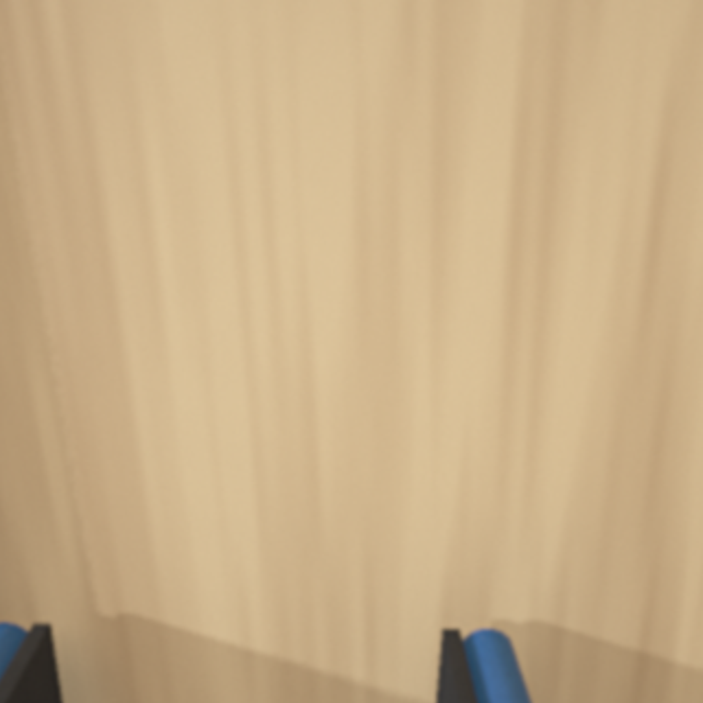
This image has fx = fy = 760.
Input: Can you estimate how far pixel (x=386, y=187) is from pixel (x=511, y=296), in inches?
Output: Roughly 0.7 inches.
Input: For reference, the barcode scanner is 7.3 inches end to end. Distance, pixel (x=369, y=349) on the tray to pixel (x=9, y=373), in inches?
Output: It comes to 1.7 inches.
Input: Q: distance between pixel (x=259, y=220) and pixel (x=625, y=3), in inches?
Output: Approximately 1.7 inches.
